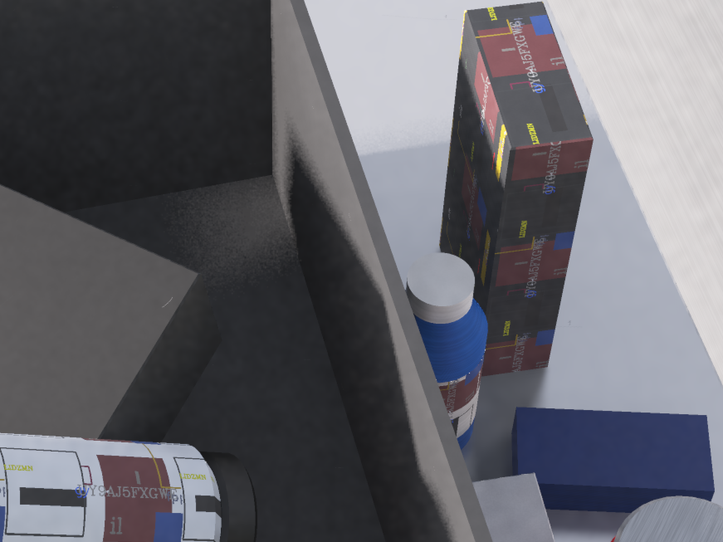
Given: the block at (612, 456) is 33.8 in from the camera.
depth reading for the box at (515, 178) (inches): 31.2
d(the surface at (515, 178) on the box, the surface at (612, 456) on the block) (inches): 6.1
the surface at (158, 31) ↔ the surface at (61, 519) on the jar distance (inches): 12.5
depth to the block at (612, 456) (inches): 33.8
